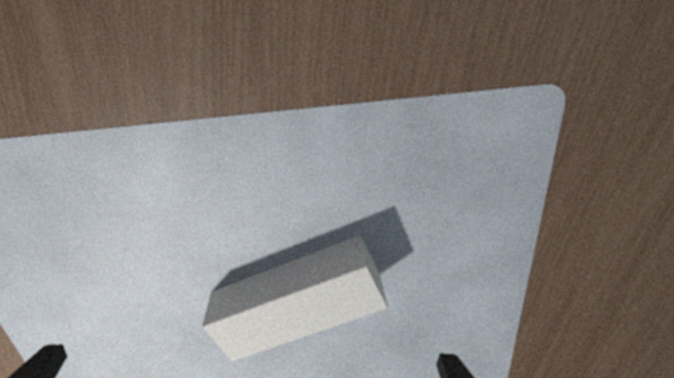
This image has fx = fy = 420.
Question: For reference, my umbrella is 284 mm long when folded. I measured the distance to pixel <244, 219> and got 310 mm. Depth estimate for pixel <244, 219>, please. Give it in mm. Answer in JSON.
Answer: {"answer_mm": 310}

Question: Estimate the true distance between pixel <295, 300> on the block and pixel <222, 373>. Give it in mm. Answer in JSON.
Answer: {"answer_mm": 154}

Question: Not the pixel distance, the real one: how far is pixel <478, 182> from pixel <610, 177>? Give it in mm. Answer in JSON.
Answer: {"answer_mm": 97}

